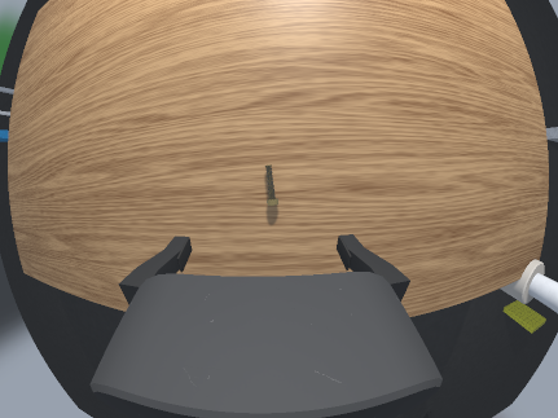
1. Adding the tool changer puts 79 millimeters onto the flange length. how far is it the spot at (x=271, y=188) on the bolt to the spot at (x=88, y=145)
I'd say 294 millimeters.
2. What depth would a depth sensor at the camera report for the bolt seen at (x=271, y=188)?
241 millimeters.
